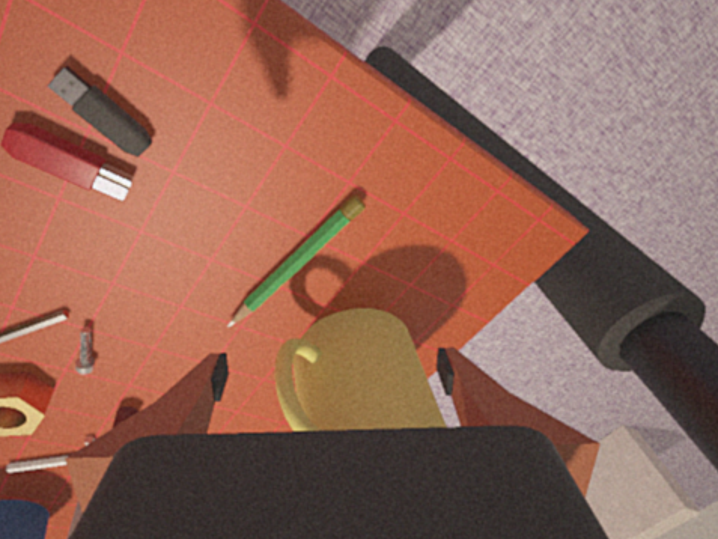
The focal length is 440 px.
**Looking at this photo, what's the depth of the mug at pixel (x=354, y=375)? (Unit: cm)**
about 27 cm

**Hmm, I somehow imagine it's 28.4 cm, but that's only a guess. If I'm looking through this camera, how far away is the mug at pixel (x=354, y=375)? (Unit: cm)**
about 27 cm

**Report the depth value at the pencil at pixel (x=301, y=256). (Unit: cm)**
about 26.2 cm

